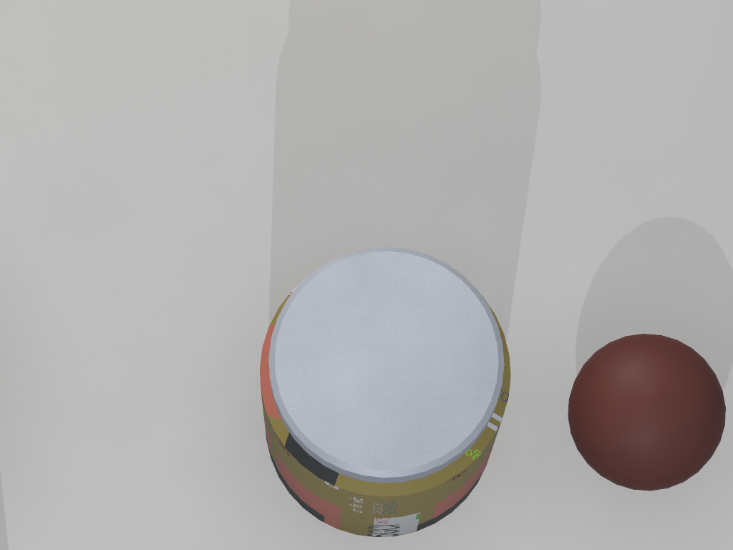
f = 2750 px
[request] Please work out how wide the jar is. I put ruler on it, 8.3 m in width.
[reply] About 8.3cm, going by the photo. Is 8.3 m a typo?
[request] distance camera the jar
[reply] roughly 90.4cm
